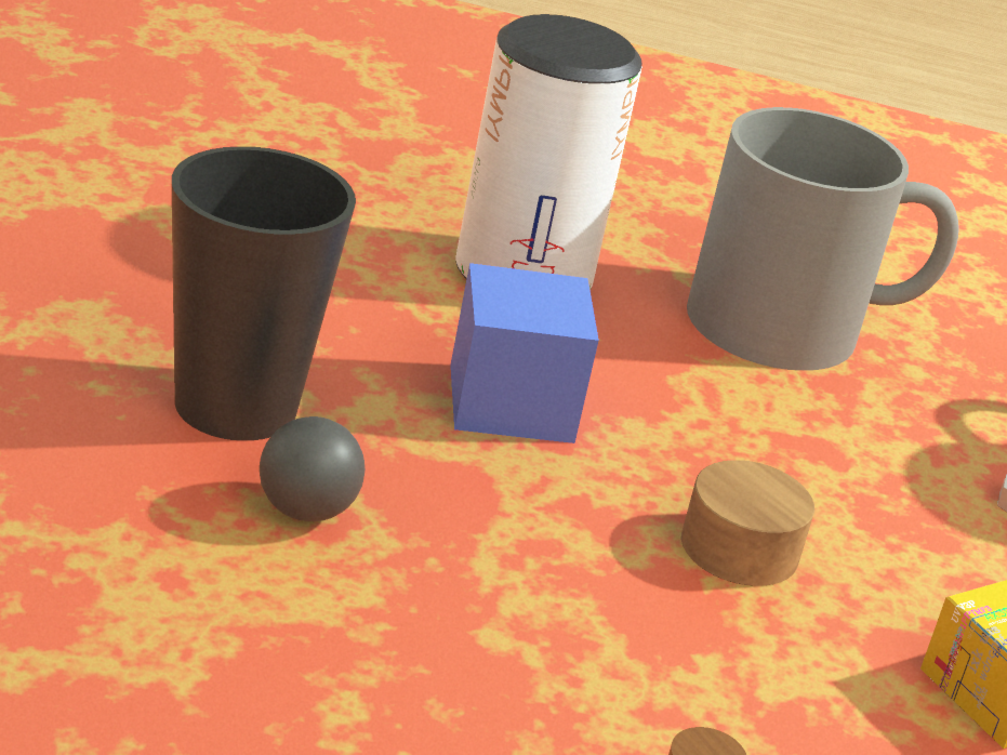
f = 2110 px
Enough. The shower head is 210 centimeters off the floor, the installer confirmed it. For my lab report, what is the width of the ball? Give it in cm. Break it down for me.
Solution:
Depth ≈ 78.7 cm
Endpoints: (259, 468), (365, 468)
Size in pixels = 365 − 259 = 106 px
Actual size = depth × size in pixels / focal length = 78.7 × 106 / 2110 = 4.0 cm
